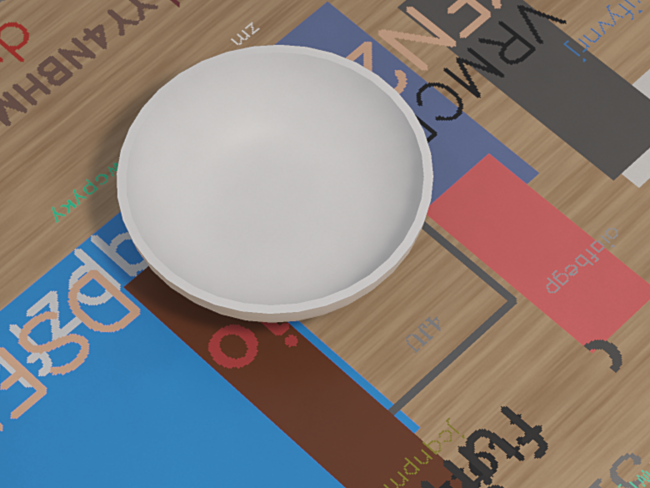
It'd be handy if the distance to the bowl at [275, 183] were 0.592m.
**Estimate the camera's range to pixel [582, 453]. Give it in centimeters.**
83.5

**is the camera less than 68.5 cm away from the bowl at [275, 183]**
no

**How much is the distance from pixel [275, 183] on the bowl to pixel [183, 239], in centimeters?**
3.8

